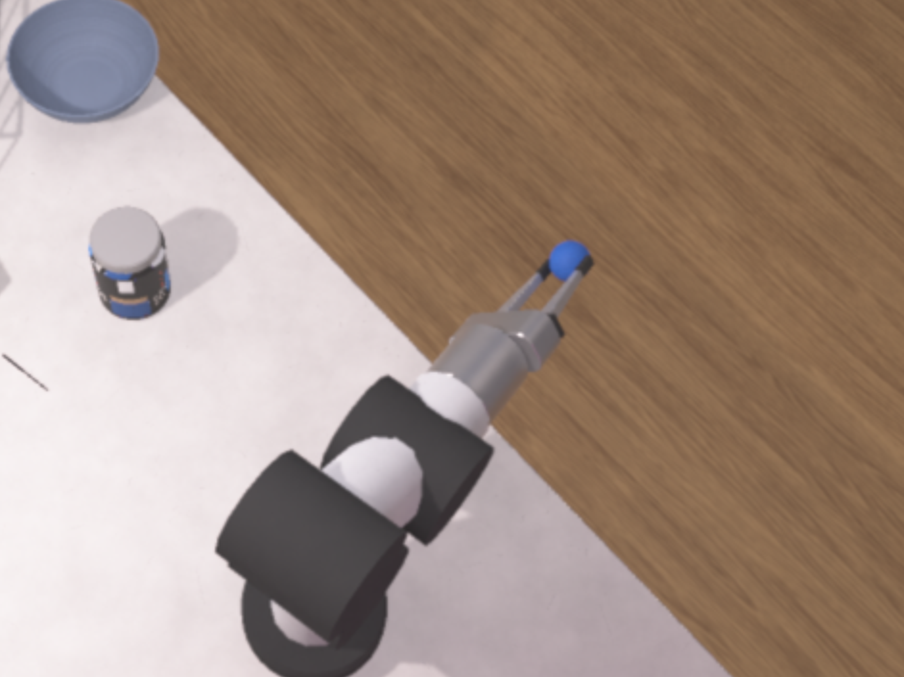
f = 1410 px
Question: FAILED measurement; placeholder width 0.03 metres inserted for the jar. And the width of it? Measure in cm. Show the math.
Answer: Depth ~ 132.6 cm
Endpoints: (93, 269), (165, 257)
Span in the image = sqrt((165 - 93)**2 + (269 - 257)**2) = 73 px
True span = depth * span in the image / focal length = 132.6 * 73 / 1410 = 6.9 cm
